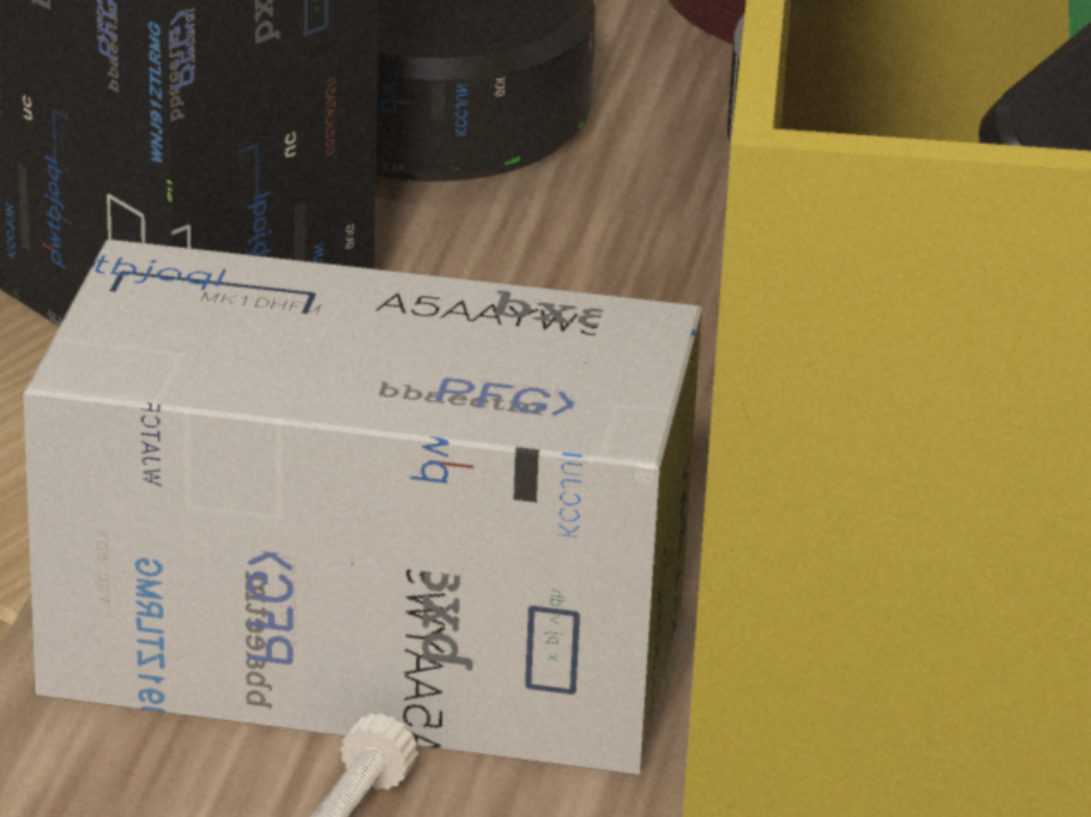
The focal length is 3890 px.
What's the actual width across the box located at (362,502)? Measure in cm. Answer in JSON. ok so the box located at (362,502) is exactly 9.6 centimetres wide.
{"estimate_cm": 9.6}
